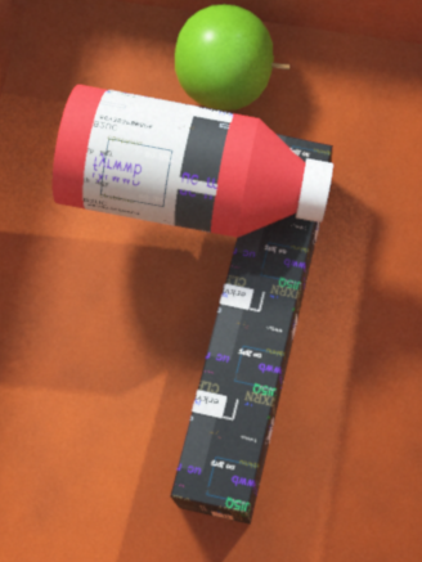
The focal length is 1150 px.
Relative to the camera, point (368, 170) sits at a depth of 65.2 centimeters.
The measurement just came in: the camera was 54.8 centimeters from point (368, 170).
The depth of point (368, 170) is 54.8 centimeters.
